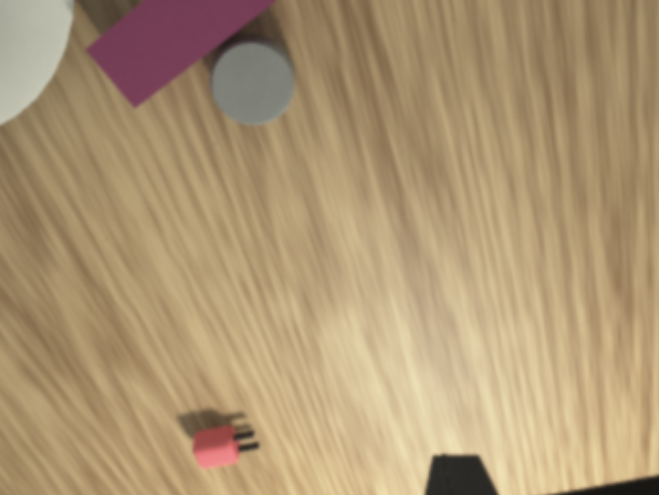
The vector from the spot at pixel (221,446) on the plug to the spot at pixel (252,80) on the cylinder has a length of 0.273 m.
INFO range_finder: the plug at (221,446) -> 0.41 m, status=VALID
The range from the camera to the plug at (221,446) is 0.41 m.
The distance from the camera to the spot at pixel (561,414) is 0.436 m.
